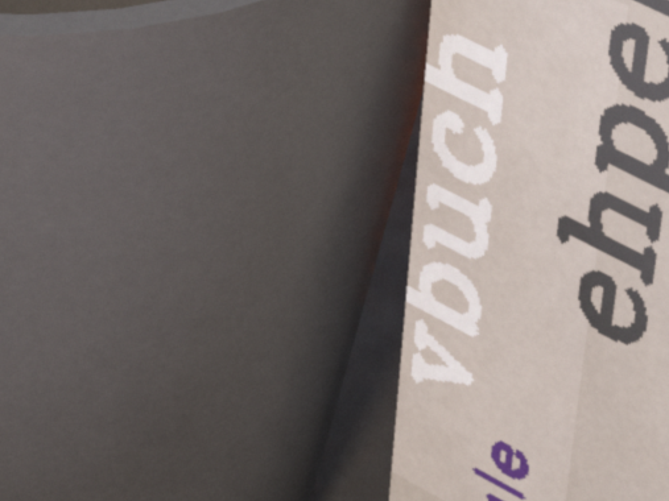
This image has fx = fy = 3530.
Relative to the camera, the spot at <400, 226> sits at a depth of 41.7 centimeters.
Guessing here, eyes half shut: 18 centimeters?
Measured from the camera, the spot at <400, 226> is 41.7 centimeters away.
